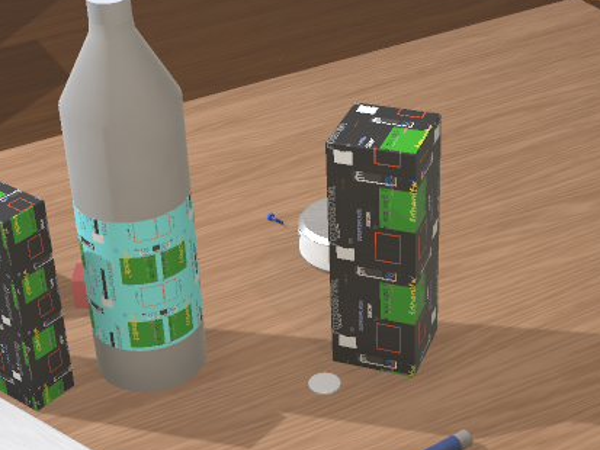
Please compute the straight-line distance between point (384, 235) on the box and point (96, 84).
0.24 metres.
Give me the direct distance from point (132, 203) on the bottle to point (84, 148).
0.05 metres.
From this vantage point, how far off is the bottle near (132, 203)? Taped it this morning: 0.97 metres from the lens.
0.97 metres.
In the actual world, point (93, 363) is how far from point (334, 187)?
0.26 metres.
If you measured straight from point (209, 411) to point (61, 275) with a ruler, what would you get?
0.25 metres.
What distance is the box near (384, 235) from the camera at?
1 metre.
